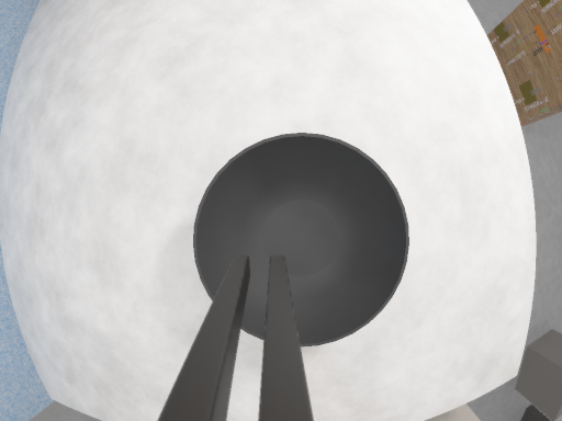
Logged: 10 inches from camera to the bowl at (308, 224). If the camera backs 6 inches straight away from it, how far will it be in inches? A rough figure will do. 16
